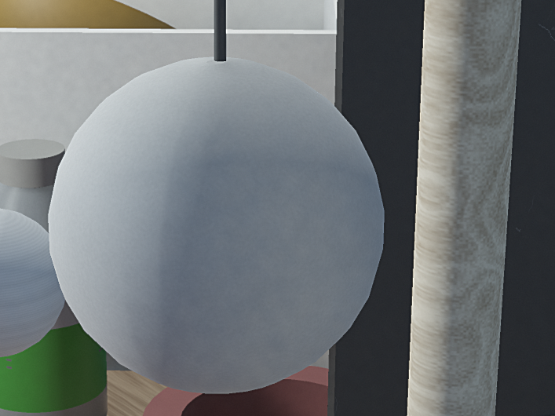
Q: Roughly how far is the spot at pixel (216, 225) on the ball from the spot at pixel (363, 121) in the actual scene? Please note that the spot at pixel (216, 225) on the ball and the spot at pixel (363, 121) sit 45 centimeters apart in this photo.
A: Straight line: 45 centimeters.
